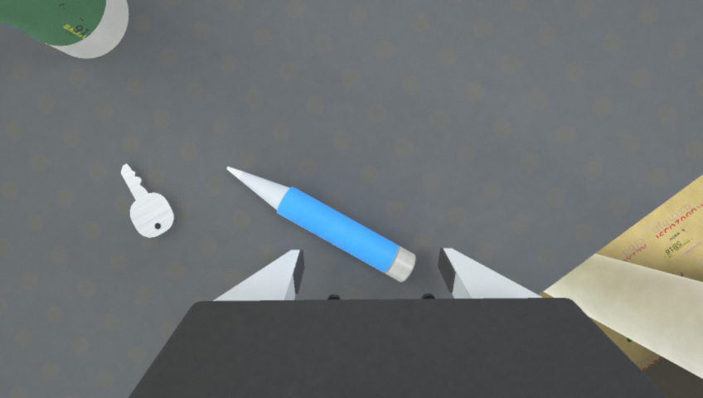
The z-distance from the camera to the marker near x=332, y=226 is 15.3 centimeters.
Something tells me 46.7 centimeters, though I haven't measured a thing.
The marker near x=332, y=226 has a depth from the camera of 15.3 centimeters.
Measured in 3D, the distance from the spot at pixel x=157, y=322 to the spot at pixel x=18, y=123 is 14.6 centimeters.
